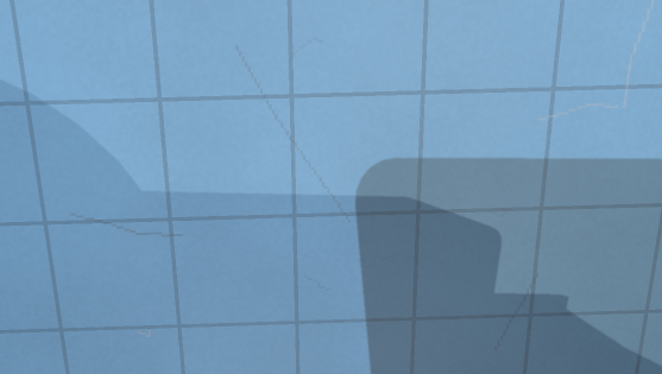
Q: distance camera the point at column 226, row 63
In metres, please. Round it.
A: approximately 0.12 meters
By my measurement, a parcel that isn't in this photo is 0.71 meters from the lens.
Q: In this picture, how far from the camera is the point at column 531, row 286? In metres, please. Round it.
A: approximately 0.13 meters
